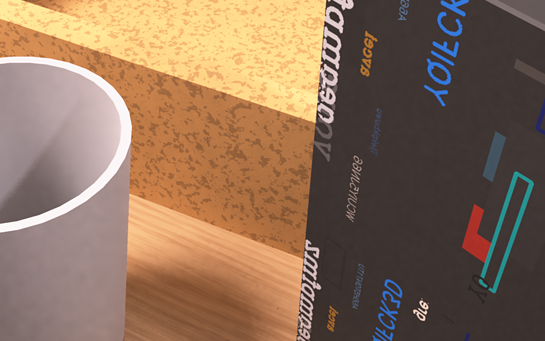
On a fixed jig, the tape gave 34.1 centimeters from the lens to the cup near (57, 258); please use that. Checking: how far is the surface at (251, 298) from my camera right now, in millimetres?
~469 millimeters
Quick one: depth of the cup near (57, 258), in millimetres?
341 millimeters
